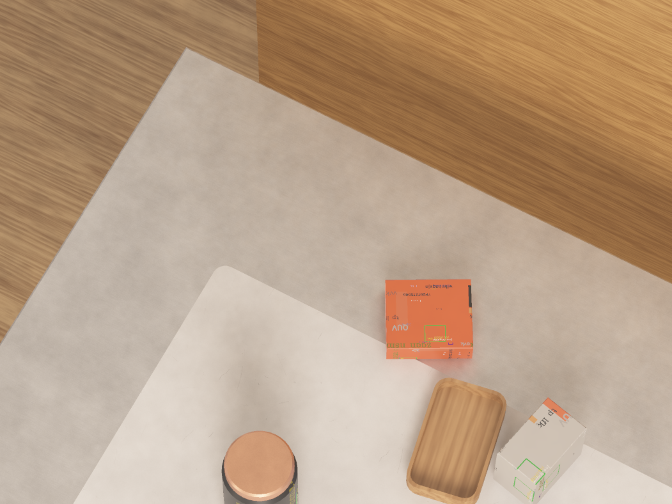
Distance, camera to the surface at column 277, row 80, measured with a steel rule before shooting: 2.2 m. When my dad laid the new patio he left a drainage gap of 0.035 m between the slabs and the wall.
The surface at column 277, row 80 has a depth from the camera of 2.2 m.
